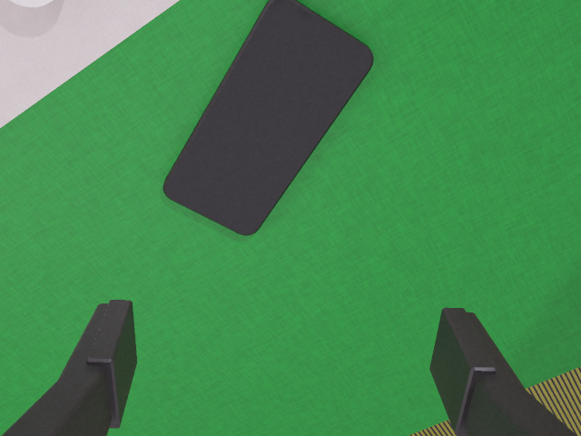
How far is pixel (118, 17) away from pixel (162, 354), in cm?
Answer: roughly 25.9 cm
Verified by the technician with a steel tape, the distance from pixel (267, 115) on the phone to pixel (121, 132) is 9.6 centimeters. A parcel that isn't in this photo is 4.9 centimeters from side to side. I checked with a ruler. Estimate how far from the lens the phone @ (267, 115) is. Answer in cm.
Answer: roughly 36.4 cm
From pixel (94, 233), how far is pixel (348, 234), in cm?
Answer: roughly 18.1 cm
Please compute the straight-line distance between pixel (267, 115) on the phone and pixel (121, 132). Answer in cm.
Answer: 9.6 cm
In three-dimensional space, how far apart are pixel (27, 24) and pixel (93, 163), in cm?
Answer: roughly 9.4 cm
